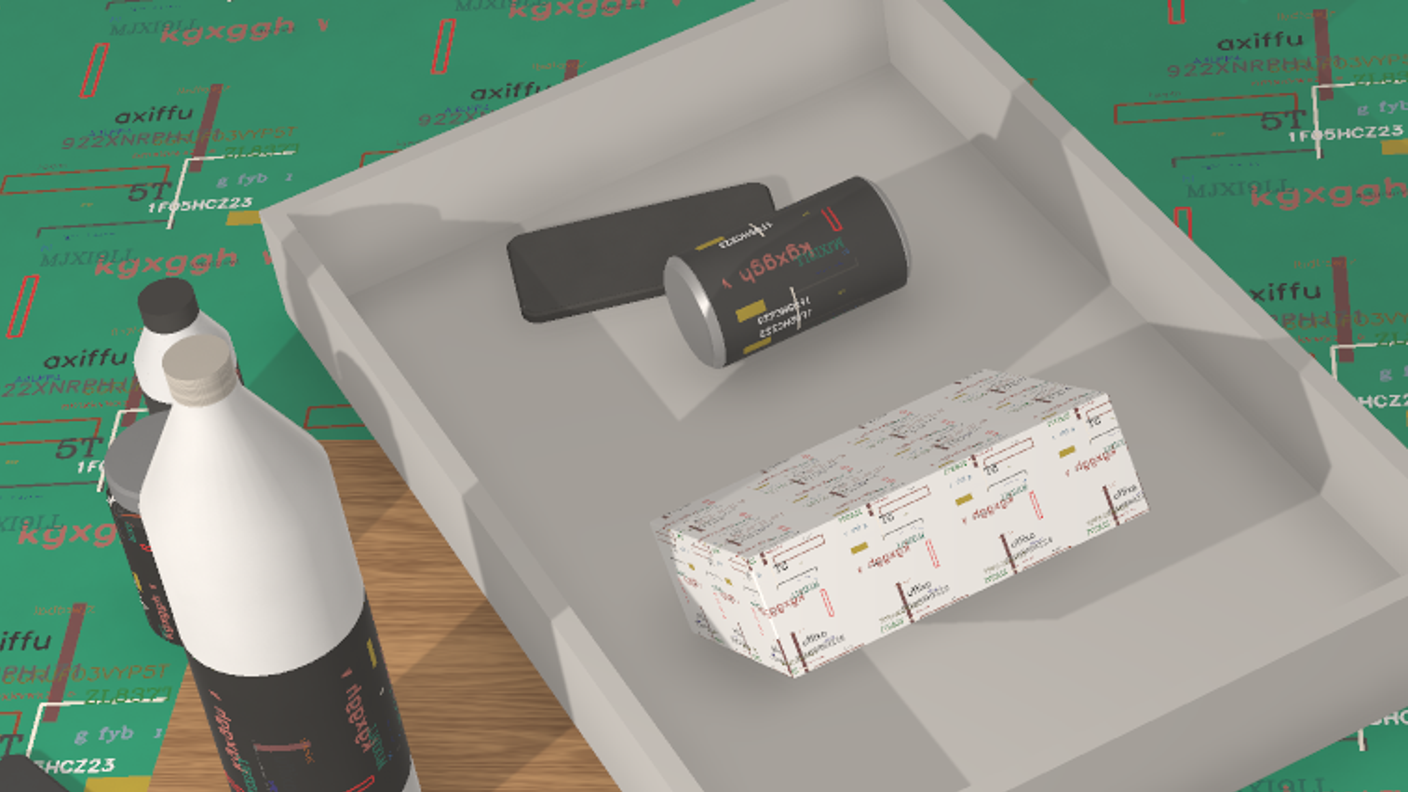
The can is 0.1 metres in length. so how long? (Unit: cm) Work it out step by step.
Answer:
Real size = 10.0 cm (your figure)
Answer: 10.0 cm
